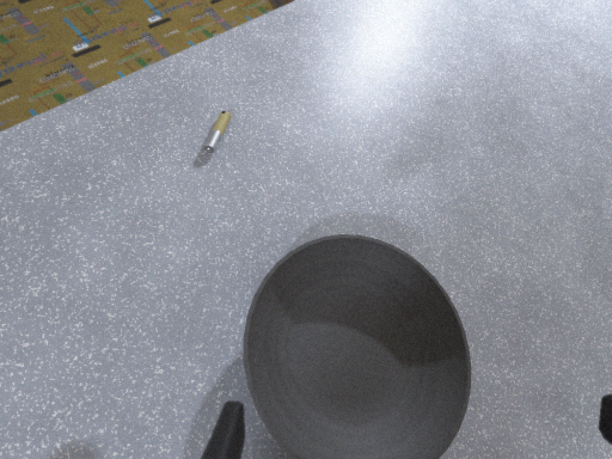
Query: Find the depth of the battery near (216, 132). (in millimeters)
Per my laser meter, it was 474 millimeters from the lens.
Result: According to the information above, 474 millimeters.
